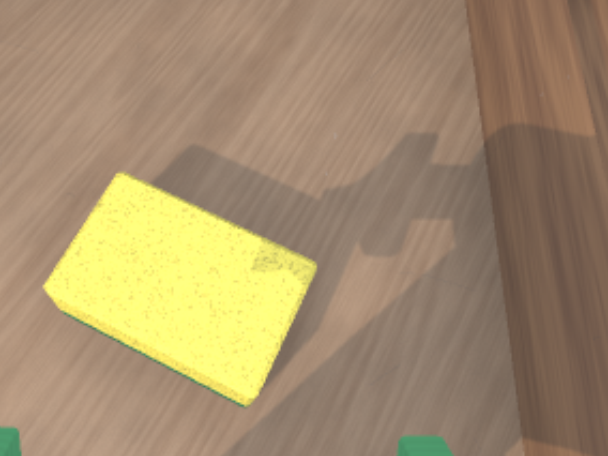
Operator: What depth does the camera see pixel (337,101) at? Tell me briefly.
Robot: Around 0.289 meters.
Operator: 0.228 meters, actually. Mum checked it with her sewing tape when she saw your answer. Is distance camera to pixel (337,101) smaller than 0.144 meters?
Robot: no
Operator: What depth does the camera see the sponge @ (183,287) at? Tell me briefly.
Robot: 0.16 meters.
